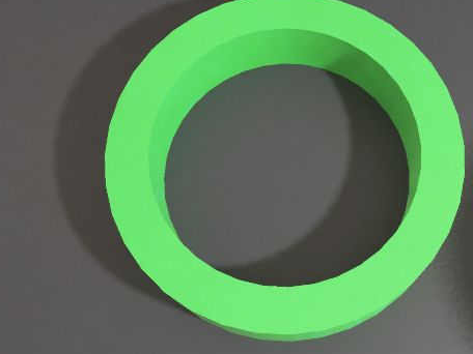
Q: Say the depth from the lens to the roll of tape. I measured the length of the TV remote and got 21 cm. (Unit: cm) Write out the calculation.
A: Physical size: about 9.9 cm
Edge pixels: (160, 287), (409, 39)
Apparent size = sqrt((409 - 160)^2 + (287 - 39)^2) = 351 px
Focal length: about 720 px
Depth = focal length * physical size / apparent size = 720 * 9.9 / 351 = 20.3 cm
